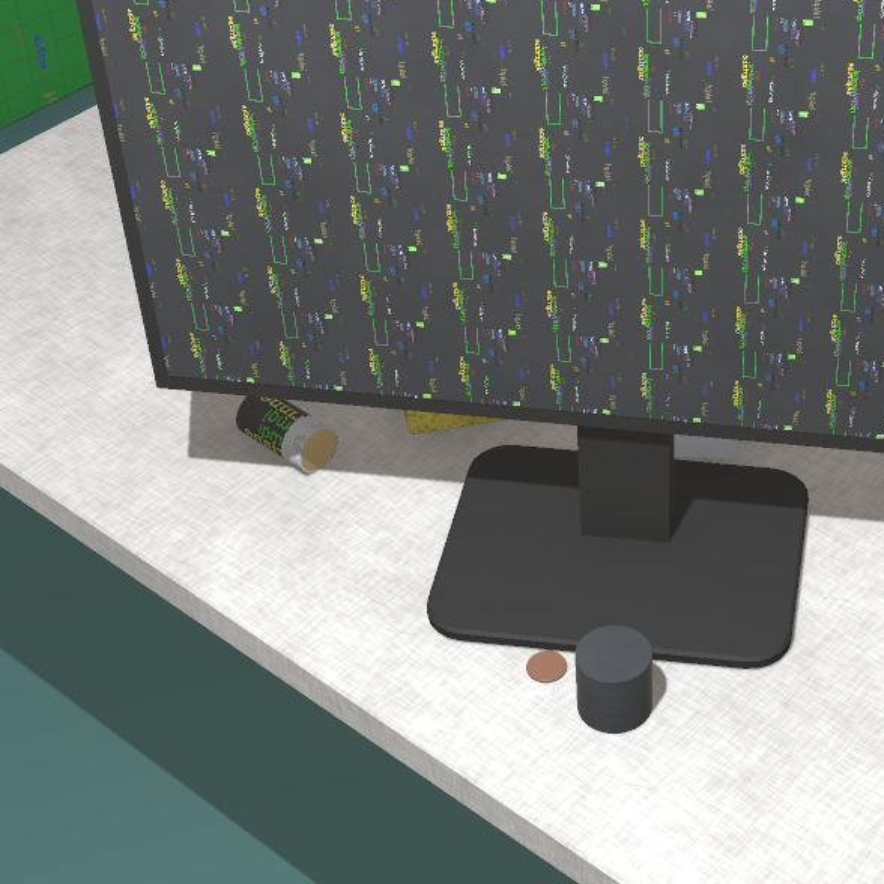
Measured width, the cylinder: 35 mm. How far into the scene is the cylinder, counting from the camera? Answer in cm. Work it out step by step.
Physical span ≈ 3.5 cm, as given
Edge pixels: (576, 679), (651, 679)
Apparent span = 651 − 576 = 75 px
Focal length ≈ 2060 px
Distance from the camera = focal length × physical span ÷ apparent span = 2060 × 3.5 ÷ 75 = 96.1 cm
